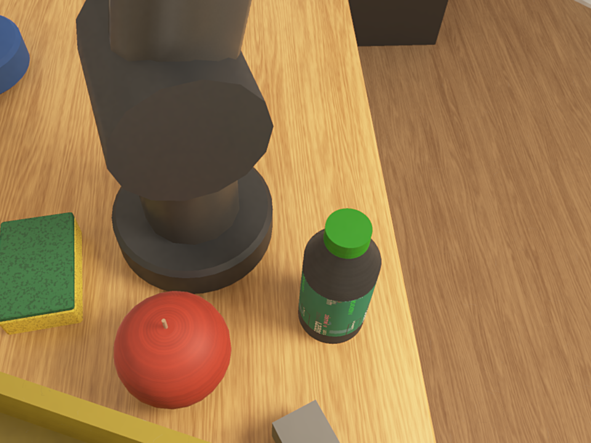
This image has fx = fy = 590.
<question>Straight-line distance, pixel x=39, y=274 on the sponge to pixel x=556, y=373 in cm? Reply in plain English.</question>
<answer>roughly 97.7 cm</answer>
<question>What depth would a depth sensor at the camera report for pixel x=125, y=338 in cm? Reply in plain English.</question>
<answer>About 38.3 cm from the camera.</answer>
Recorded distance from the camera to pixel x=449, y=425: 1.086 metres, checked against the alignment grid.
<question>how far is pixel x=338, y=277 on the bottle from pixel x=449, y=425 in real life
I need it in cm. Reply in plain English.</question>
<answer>It comes to 80.8 cm.</answer>
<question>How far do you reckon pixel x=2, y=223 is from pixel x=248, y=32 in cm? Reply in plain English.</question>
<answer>35.4 cm</answer>
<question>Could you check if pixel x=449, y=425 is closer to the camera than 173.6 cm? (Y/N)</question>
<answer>Y</answer>
